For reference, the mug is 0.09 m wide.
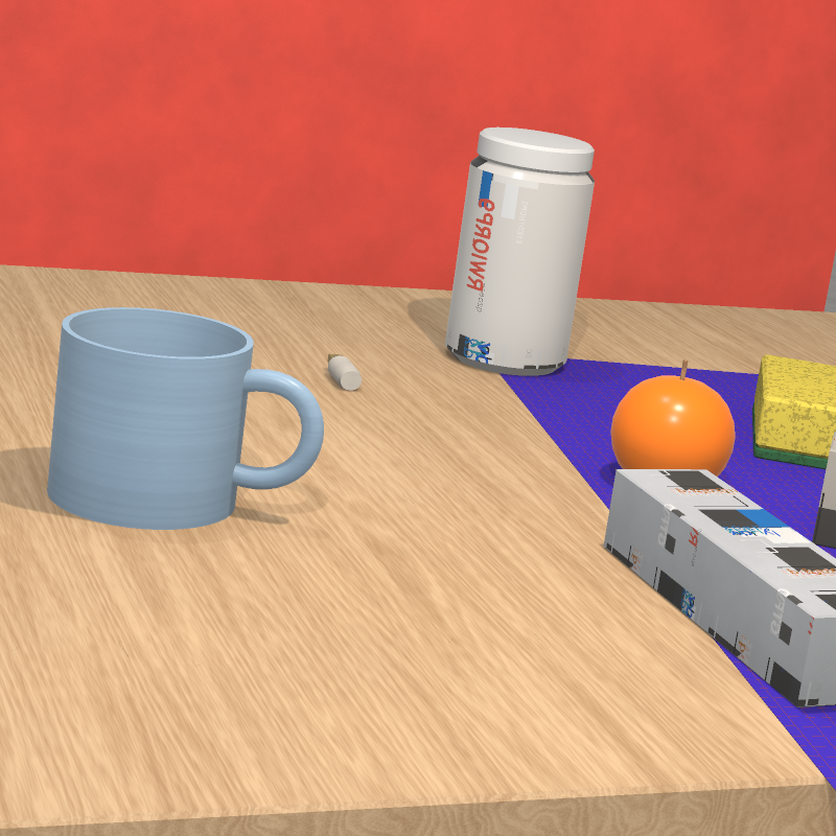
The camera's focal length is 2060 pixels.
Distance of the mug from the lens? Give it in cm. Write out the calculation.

Actual size = 9.0 cm (your figure)
Opposite edges: (55, 410), (323, 434)
Apparent size = sqrt((323 - 55)^2 + (434 - 410)^2) = 269 px
Distance = focal length * actual size / apparent size = 2060 * 9.0 / 269 = 68.9 cm
